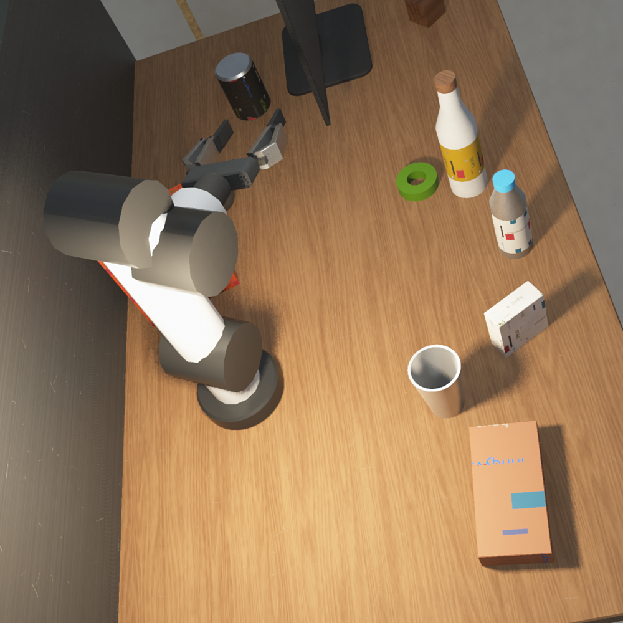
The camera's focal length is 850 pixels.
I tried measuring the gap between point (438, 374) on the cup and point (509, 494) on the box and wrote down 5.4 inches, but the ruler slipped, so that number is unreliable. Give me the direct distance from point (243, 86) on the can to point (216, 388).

about 24.8 inches

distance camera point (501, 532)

about 40.9 inches

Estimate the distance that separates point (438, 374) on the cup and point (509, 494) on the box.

about 7.8 inches

